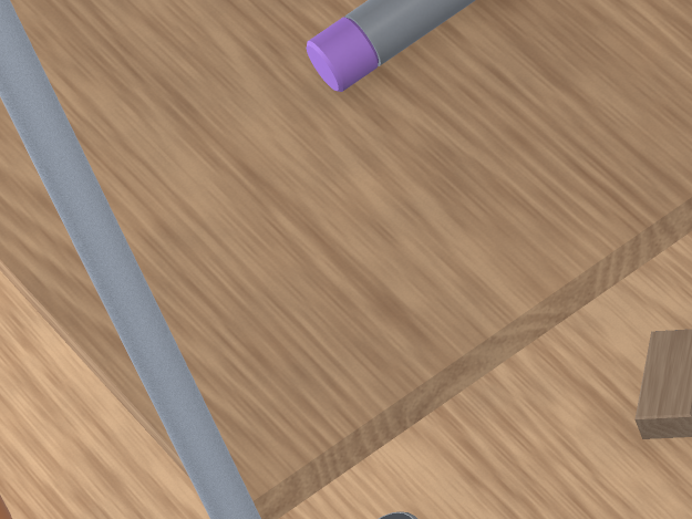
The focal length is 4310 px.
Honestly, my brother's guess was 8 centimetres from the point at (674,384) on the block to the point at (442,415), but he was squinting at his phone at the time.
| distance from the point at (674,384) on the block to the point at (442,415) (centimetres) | 9.4 |
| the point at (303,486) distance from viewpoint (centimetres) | 116.4 |
